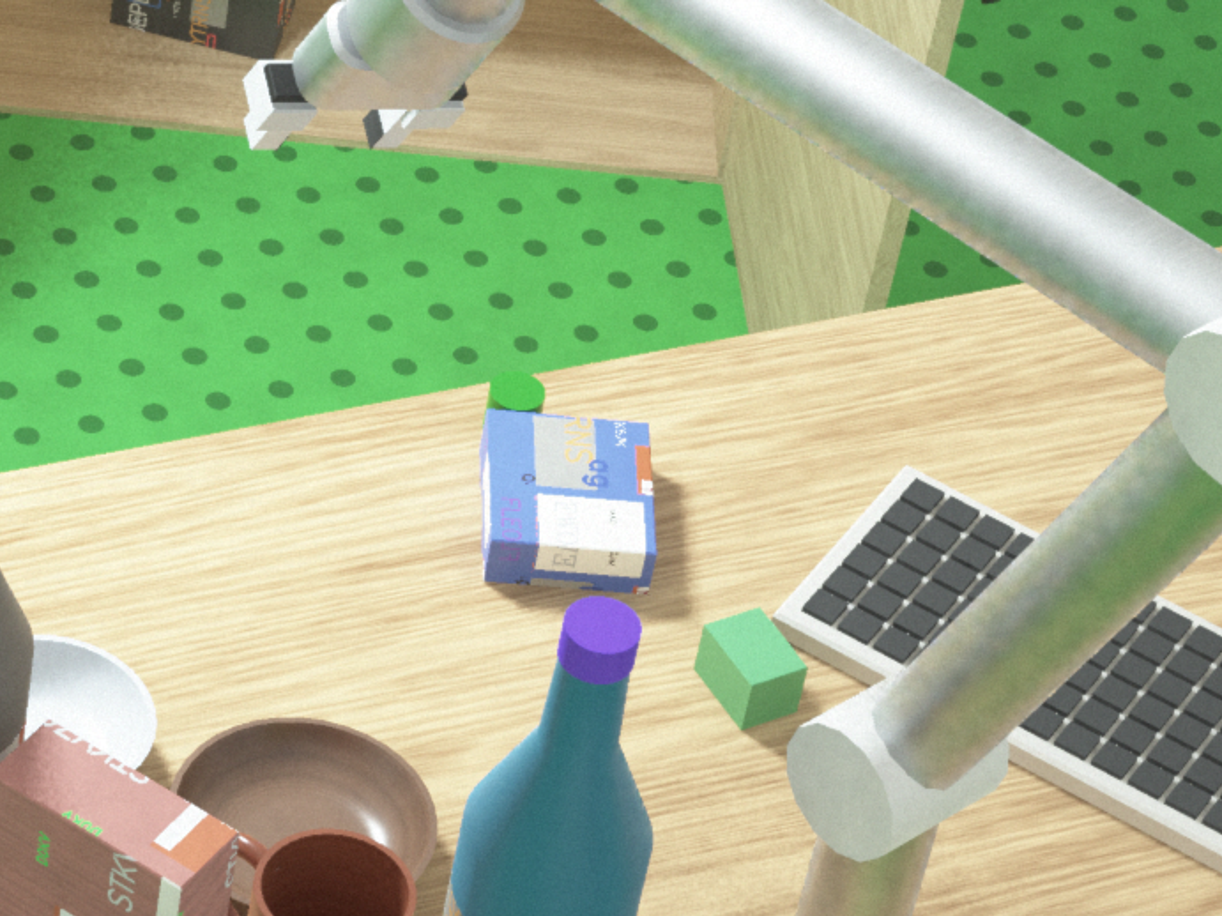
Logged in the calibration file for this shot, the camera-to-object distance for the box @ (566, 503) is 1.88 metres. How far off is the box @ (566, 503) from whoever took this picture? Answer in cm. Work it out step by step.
Distance from the camera = 188.0 cm (given)
No estimate is needed, so the answer is 188.0 cm.
